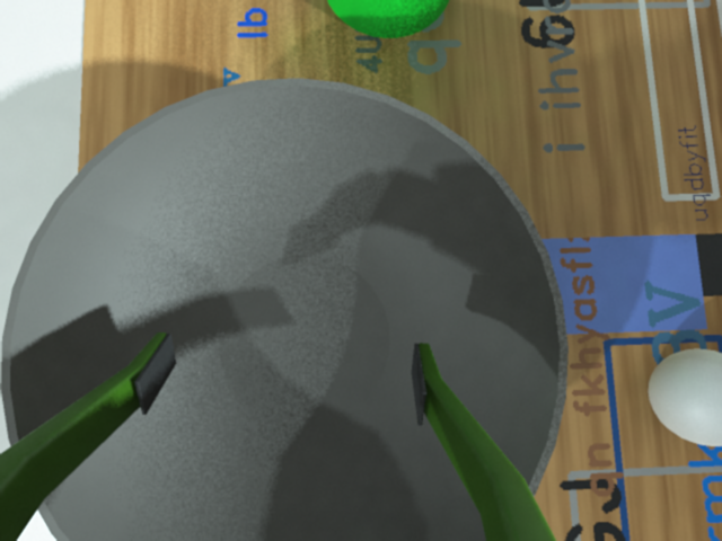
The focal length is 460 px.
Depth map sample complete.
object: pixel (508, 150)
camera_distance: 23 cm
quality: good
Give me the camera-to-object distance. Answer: 23 cm
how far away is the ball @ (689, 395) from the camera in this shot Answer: 18 cm
